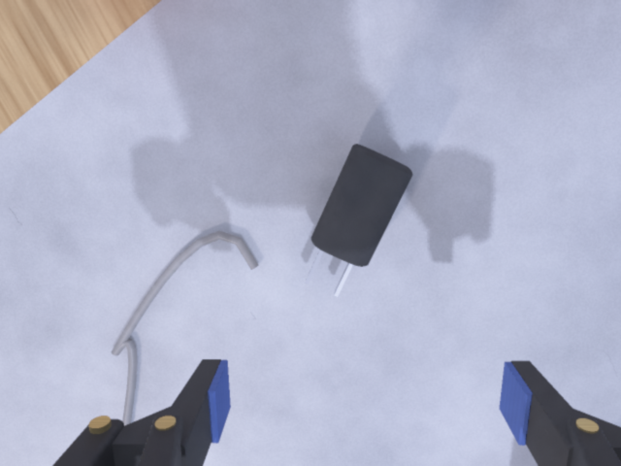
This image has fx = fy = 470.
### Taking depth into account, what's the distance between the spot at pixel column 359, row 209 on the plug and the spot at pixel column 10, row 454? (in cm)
Close to 22.1 cm.

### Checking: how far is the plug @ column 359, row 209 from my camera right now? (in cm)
Estimated at 17 cm.

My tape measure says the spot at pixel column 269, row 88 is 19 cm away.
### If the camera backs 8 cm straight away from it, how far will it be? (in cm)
That comes to 27 cm.

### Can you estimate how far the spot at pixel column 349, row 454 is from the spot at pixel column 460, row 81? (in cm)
17.7 cm

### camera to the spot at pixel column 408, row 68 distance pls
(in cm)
The depth is 18.2 cm.

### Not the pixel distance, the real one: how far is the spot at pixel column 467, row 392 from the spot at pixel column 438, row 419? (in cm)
1.9 cm

